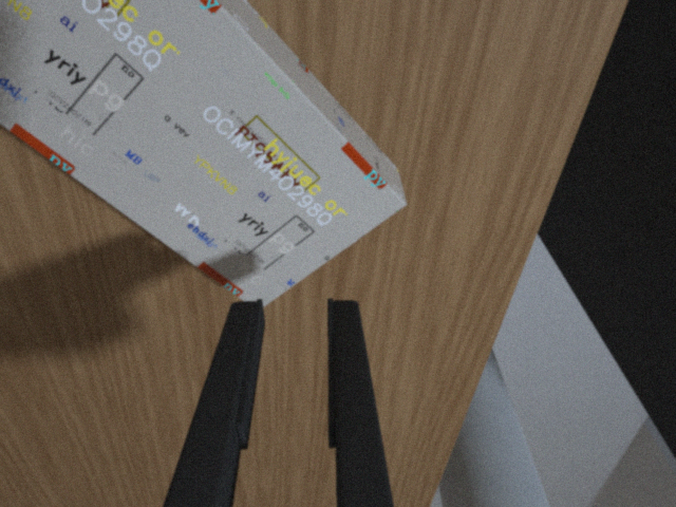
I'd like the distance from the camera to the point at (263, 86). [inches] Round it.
6
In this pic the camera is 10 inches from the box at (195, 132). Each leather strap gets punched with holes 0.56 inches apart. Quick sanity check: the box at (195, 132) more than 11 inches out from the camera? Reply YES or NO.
NO
